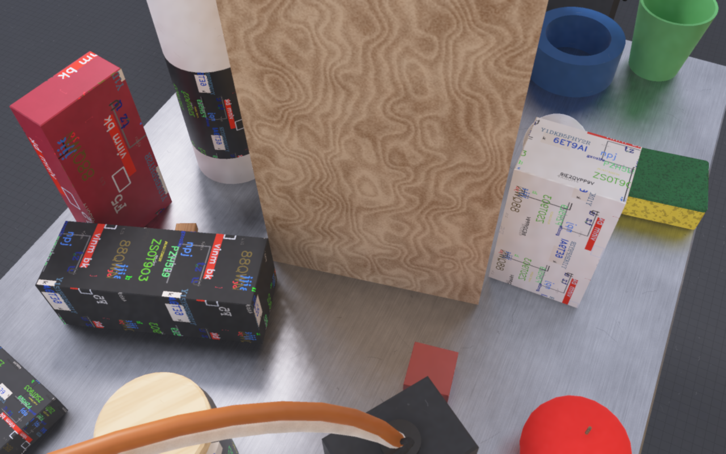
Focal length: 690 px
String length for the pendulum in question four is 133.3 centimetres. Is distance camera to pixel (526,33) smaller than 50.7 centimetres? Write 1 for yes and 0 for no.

1

